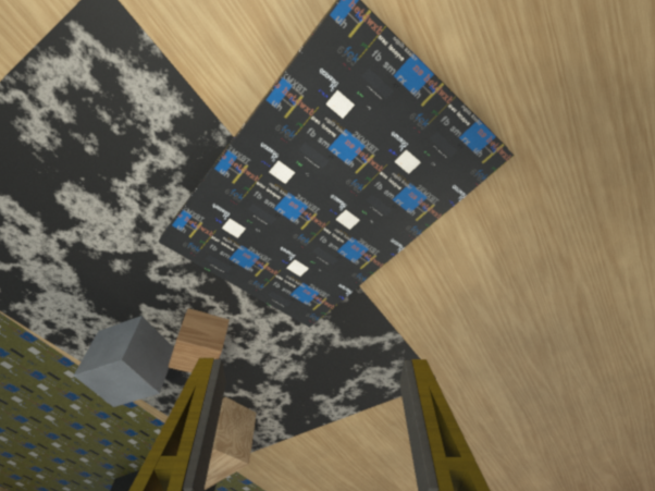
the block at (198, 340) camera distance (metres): 0.374
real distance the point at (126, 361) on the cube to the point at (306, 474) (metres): 0.347
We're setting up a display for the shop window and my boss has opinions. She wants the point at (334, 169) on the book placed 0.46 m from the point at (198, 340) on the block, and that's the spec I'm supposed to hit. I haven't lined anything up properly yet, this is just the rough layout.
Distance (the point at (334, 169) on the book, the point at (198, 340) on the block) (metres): 0.196
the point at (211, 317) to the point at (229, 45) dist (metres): 0.24
